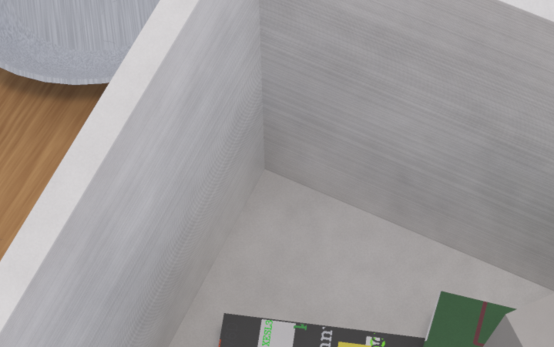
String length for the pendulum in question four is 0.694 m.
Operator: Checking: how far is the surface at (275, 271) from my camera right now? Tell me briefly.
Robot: That's 0.743 m.
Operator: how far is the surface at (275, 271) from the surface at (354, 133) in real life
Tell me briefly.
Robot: Looks like 0.091 m.
